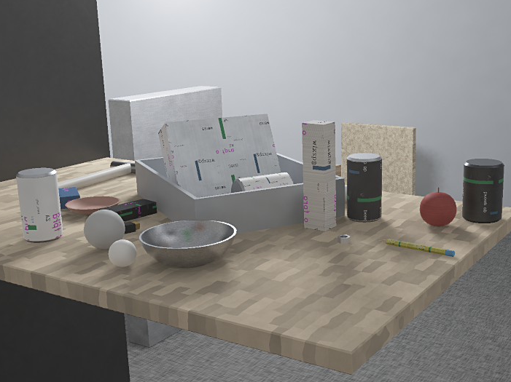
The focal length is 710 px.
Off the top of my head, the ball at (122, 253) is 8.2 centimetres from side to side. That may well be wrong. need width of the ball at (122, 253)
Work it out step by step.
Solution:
Depth ≈ 110.7 cm
Endpoints: (108, 253), (136, 253)
Apparent span = 136 - 108 = 28 px
True span = depth × apparent span / focal length = 110.7 × 28 / 710 = 4.4 cm
